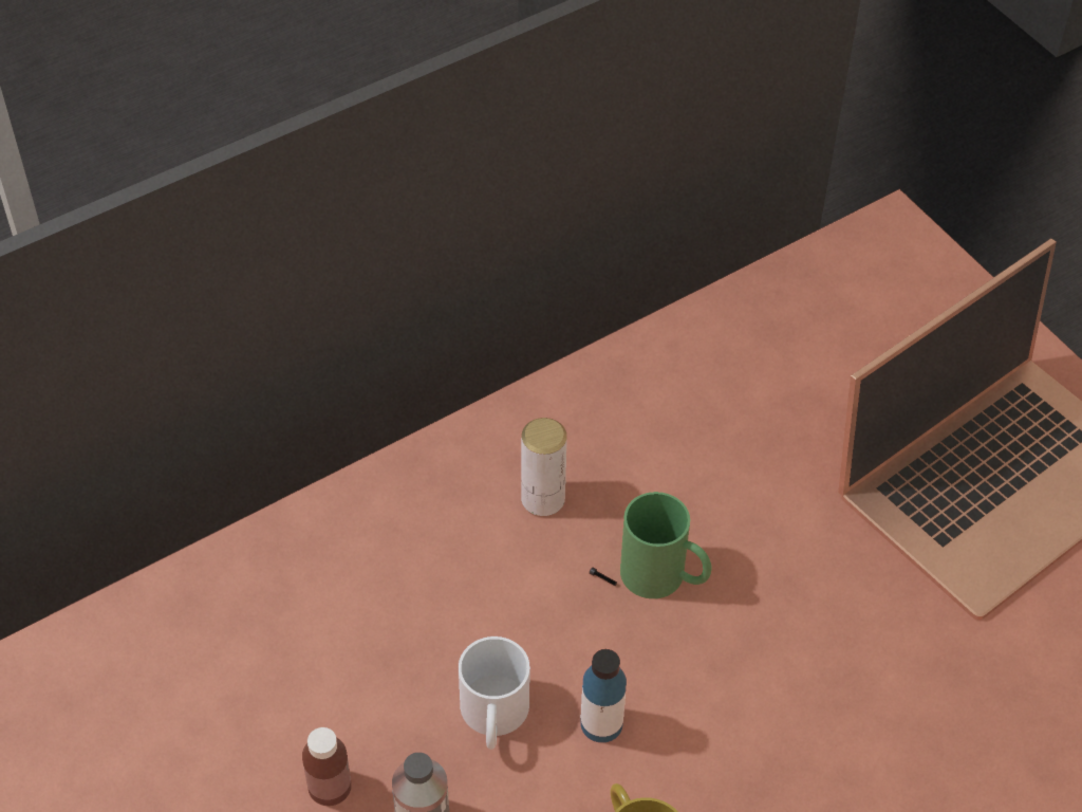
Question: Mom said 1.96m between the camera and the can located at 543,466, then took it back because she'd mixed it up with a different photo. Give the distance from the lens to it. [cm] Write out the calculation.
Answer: Real span ≈ 5.2 cm
Endpoints: (521, 466), (565, 466)
Span in pixels = 565 - 521 = 44 px
Focal length ≈ 1900 px
Depth = focal length × real span / span in pixels = 1900 × 5.2 / 44 = 224.5 cm
